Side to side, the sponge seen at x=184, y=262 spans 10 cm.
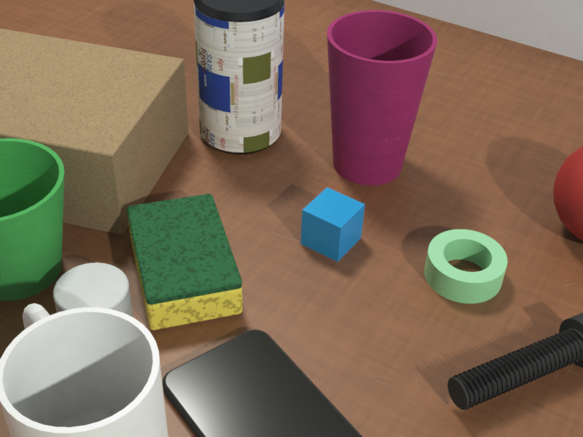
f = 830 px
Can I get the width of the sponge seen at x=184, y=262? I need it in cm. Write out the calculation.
True span = 10.0 cm (given)
Answer: 10.0 cm
